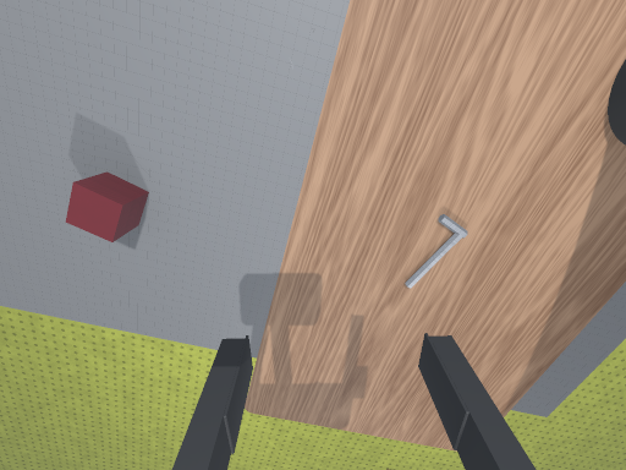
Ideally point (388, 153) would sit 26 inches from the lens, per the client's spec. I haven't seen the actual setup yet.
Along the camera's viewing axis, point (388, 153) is 8 inches out.
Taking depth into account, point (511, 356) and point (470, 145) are 9 inches apart.
